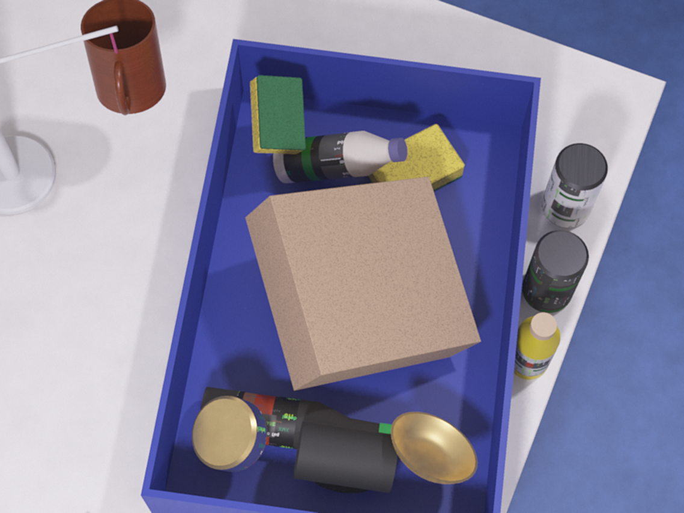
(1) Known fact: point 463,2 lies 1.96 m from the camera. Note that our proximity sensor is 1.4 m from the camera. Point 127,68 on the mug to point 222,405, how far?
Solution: 0.31 m
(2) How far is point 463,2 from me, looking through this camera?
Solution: 1.96 m
